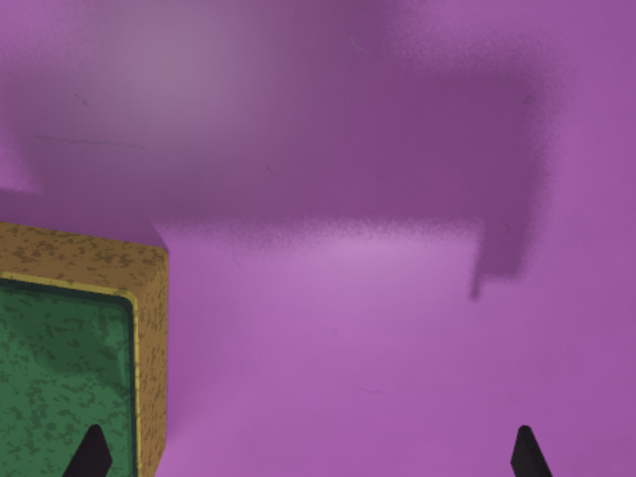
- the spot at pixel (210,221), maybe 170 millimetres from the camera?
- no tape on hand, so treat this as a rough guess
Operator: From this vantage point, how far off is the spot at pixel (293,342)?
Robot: 181 millimetres
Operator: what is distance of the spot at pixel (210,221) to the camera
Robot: 160 millimetres
